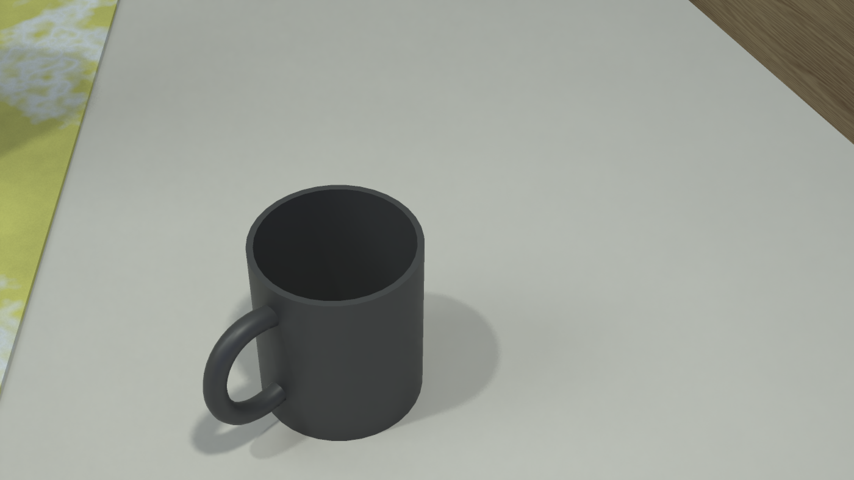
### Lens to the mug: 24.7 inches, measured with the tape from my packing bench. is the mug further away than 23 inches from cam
Yes.

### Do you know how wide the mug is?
3.6 inches.

